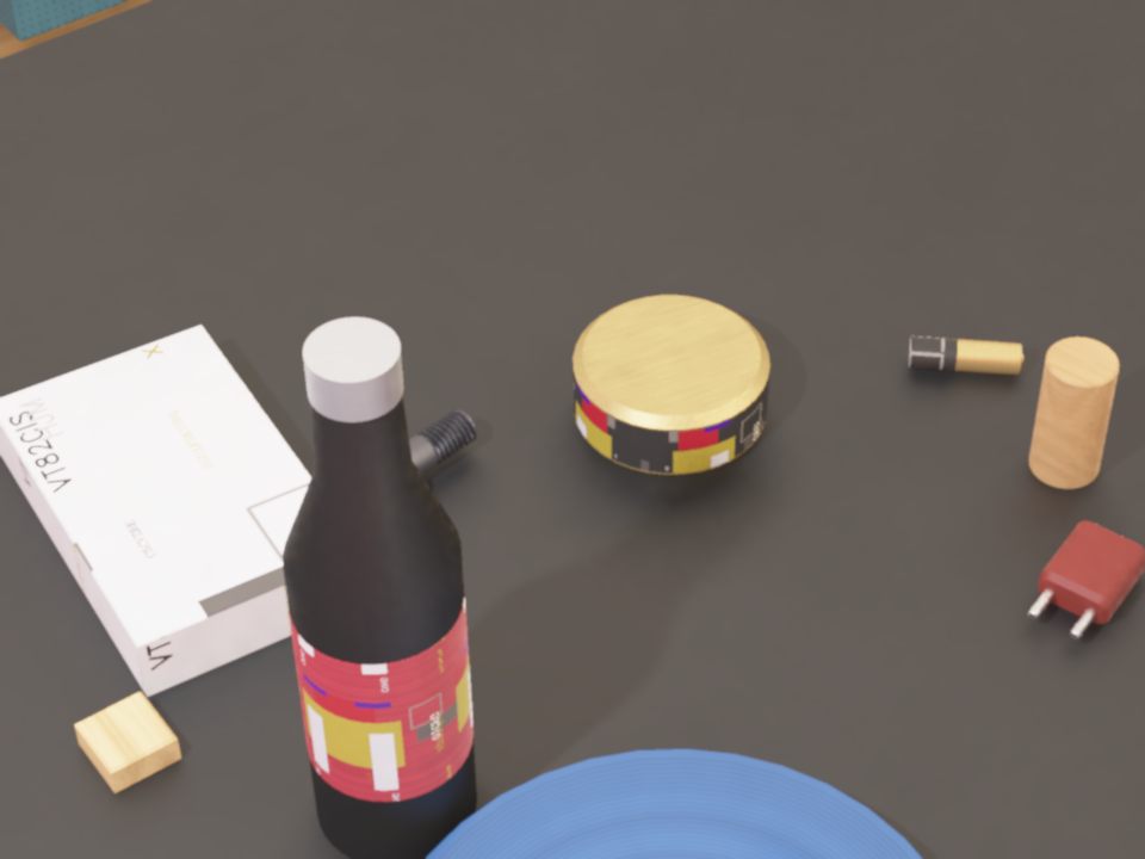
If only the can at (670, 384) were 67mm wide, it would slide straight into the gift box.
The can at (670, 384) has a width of 83mm.
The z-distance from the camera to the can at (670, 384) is 1045mm.
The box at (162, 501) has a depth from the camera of 989mm.
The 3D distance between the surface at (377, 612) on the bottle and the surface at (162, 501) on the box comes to 217mm.
